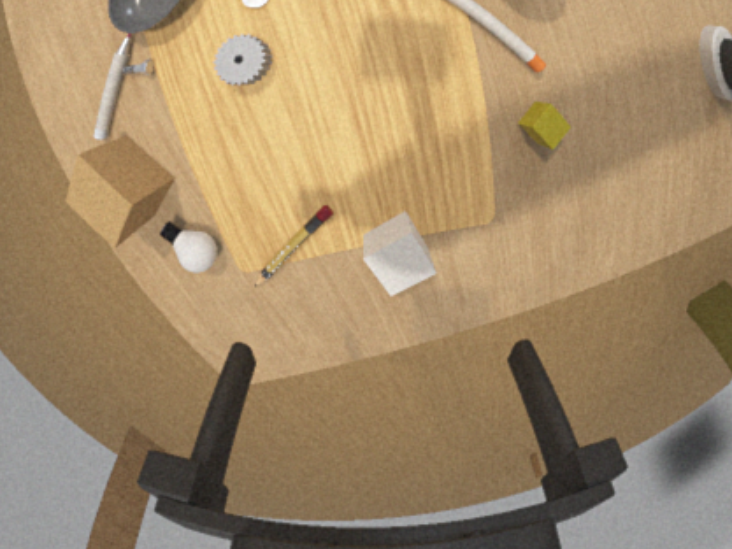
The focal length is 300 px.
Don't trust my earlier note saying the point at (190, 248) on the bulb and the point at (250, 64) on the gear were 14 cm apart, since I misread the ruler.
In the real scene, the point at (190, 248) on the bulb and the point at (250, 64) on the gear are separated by 15.3 cm, point to point.
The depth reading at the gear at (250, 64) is 16.1 cm.
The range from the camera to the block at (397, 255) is 21.9 cm.
